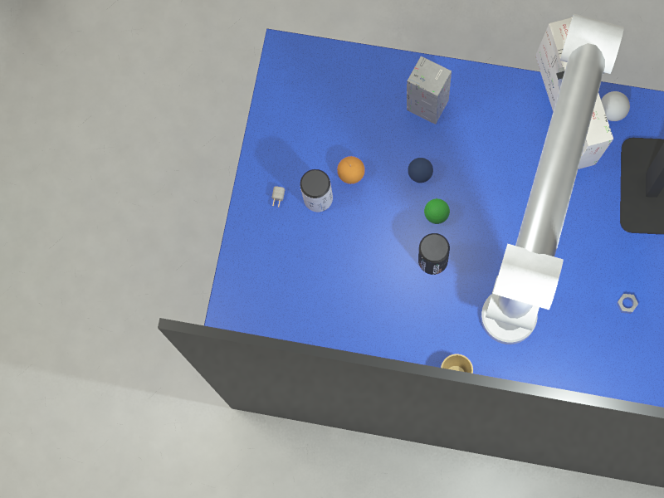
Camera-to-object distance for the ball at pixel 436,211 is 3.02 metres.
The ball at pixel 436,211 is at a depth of 3.02 metres.
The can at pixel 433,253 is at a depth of 2.93 metres.
